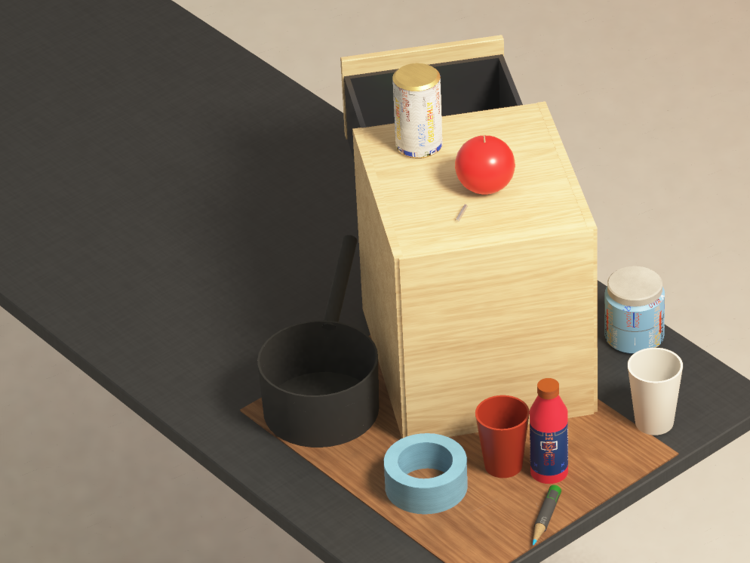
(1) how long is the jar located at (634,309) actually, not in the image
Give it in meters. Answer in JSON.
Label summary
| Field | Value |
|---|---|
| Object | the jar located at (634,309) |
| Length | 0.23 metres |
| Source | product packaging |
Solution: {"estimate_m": 0.23}
